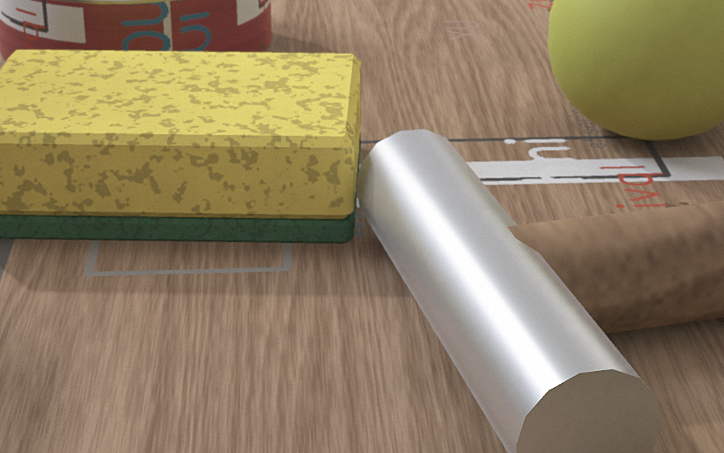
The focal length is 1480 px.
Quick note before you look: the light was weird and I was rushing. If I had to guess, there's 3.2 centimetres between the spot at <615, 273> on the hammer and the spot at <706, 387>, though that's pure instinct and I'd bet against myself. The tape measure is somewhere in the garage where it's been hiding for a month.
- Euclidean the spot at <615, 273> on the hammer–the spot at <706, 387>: 2.9 centimetres
